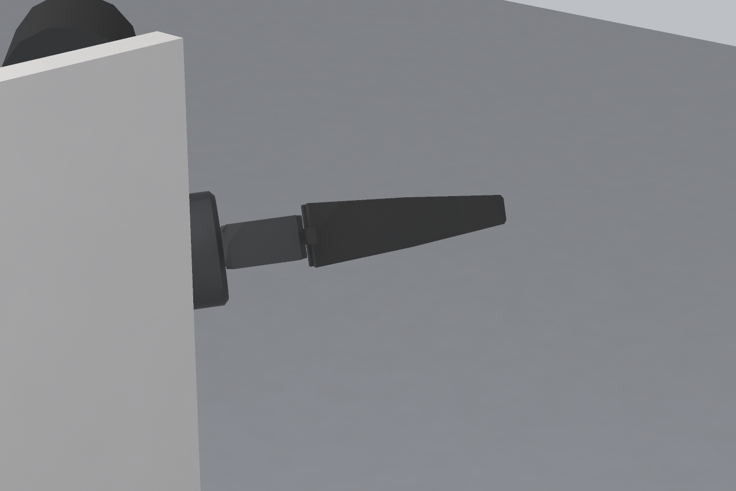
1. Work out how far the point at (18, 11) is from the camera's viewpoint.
The depth is 574.7 cm.
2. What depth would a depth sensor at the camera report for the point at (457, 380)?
Roughly 297.3 cm.
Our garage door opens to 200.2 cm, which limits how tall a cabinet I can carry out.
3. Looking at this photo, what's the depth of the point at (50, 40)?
About 81.2 cm from the camera.
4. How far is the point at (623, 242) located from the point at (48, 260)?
It comes to 299.9 cm.
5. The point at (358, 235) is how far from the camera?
Looks like 88.7 cm.
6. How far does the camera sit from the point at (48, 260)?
I'd estimate 74.7 cm.
